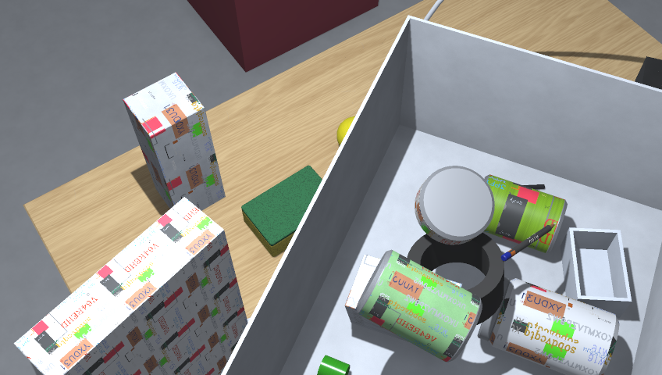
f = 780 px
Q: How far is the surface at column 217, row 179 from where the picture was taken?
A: 1052 mm.
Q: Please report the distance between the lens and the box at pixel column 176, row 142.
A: 943 mm.
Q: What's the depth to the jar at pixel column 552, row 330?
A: 891 mm.
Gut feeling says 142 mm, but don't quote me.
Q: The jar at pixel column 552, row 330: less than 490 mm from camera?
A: Nope.
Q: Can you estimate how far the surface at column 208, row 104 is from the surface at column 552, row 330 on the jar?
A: 1449 mm.
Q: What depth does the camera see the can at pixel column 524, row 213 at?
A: 990 mm.
